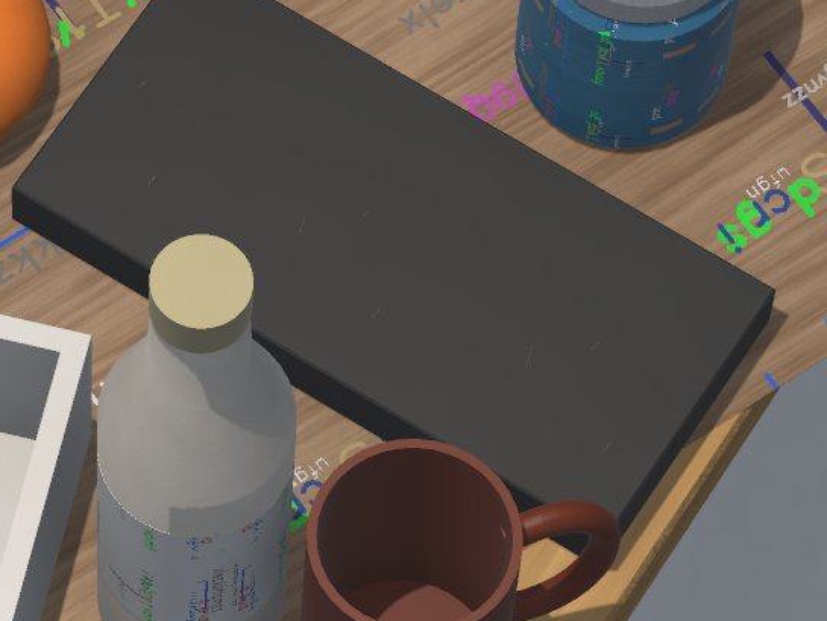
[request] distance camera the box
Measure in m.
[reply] 2.13 m.
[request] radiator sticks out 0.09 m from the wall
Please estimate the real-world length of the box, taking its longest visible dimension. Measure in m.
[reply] 0.23 m.
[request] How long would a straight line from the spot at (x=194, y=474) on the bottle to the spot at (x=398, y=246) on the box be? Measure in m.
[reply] 0.2 m.
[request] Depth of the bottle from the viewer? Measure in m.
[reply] 1.95 m.
